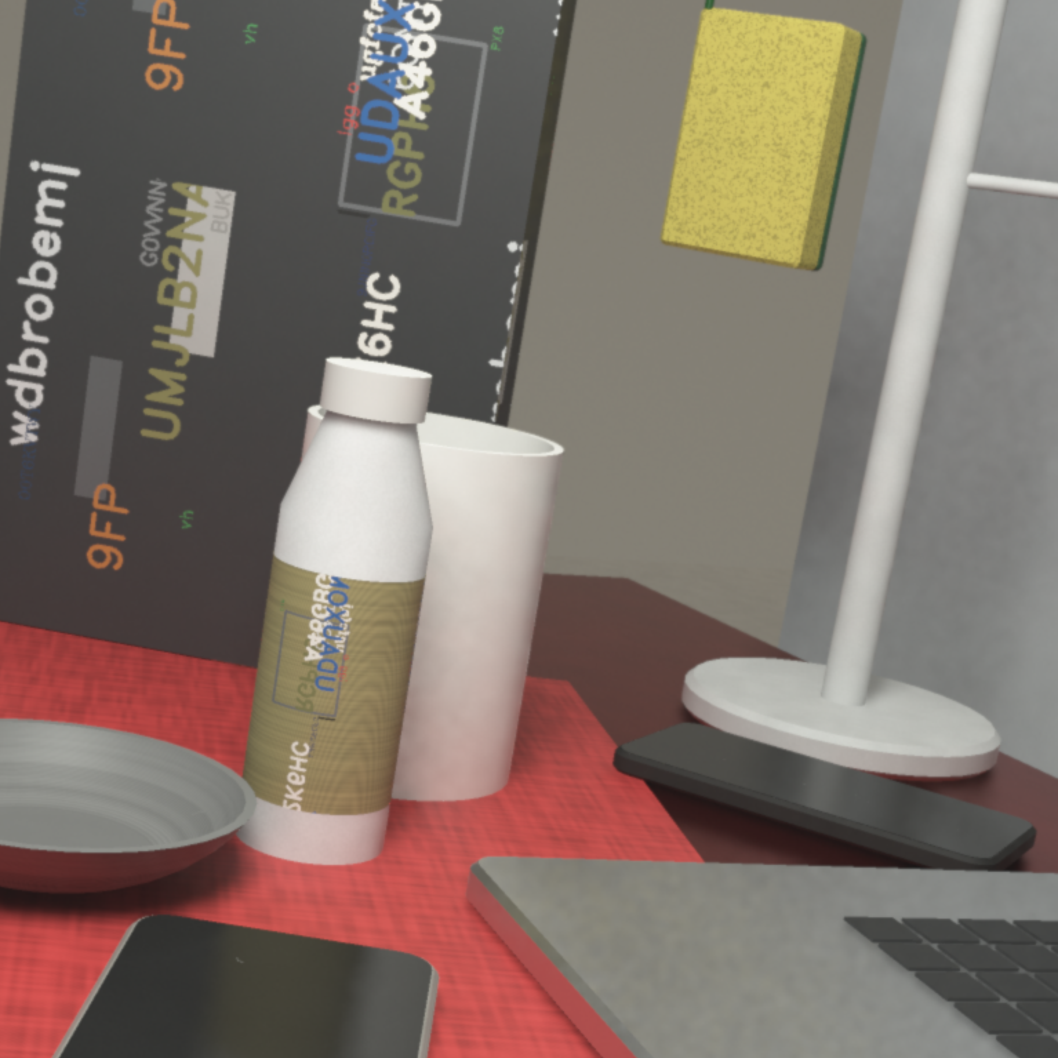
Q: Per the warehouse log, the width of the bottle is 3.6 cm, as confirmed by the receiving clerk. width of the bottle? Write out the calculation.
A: Physical span ≈ 3.6 cm, as given
Answer: 3.6 cm
